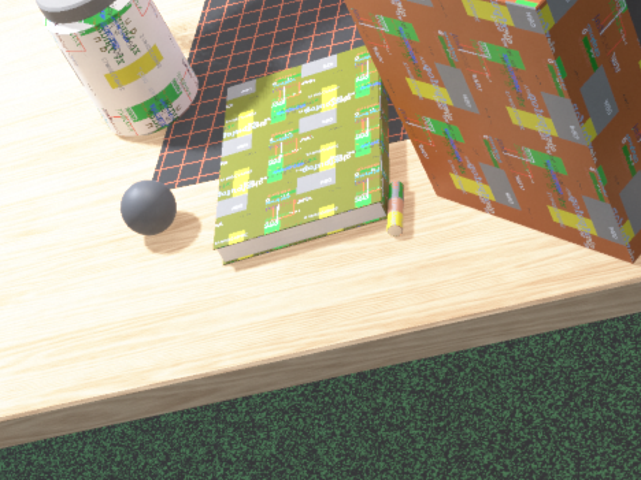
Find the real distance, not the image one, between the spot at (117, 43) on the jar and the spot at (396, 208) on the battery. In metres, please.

0.267 m

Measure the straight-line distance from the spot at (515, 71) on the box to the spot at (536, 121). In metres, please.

0.038 m

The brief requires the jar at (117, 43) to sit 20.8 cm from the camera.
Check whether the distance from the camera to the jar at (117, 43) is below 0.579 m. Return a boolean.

False

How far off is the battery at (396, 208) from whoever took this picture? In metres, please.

1.117 m

